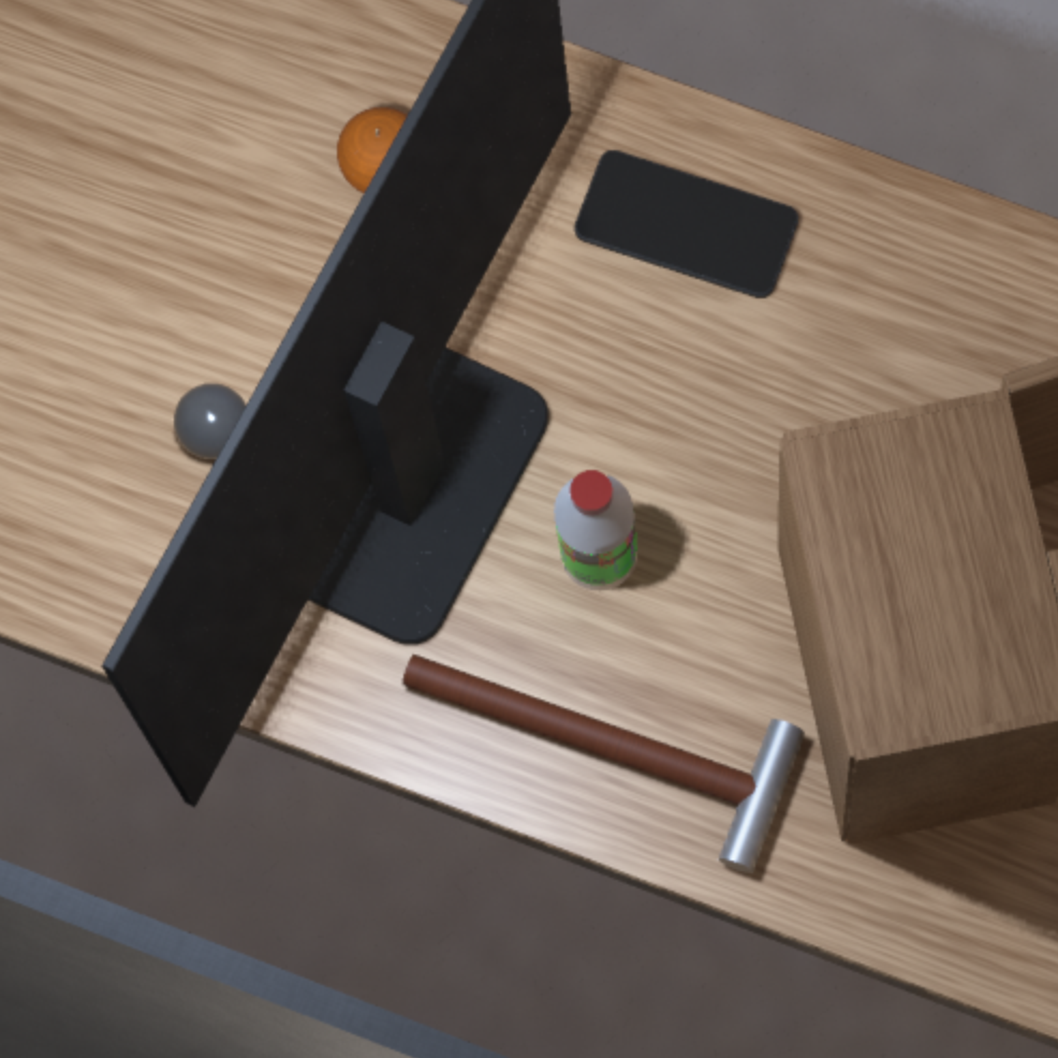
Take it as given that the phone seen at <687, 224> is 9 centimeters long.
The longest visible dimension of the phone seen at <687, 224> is 9 centimeters.
